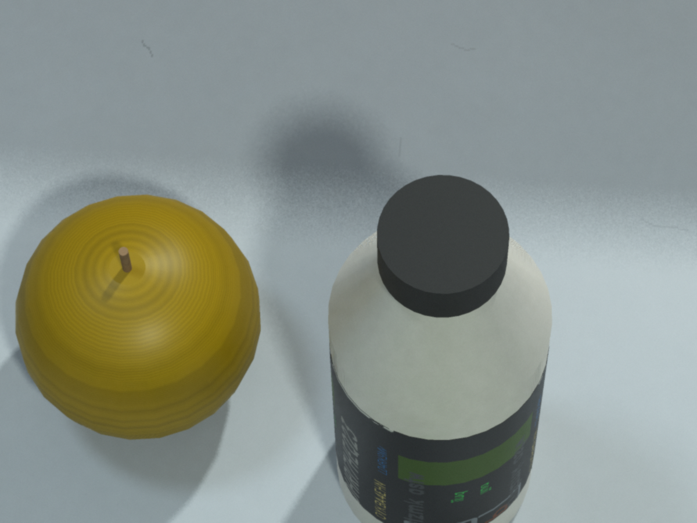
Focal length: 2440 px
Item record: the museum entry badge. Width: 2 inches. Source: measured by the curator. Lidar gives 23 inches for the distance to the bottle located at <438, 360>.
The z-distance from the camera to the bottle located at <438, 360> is 23 inches.
